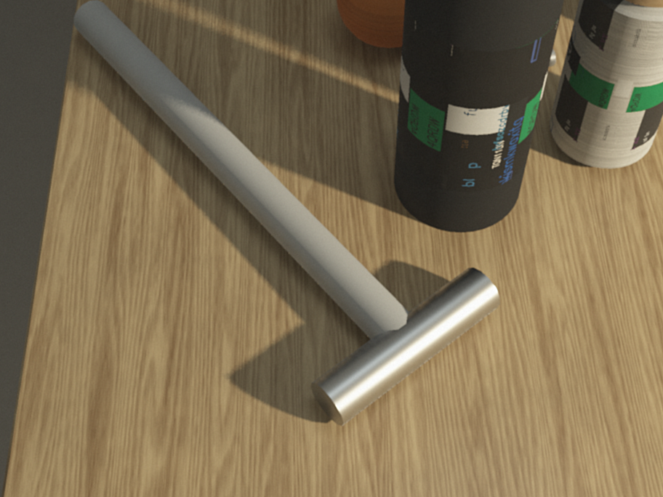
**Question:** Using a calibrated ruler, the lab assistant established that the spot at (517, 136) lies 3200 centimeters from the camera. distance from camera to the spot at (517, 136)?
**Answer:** About 55.7 centimeters, going by the photo. Is 3200 centimeters a typo?

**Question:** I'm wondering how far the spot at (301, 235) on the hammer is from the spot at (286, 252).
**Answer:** 2.7 centimeters

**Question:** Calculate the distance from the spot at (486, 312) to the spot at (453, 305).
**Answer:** 2.3 centimeters

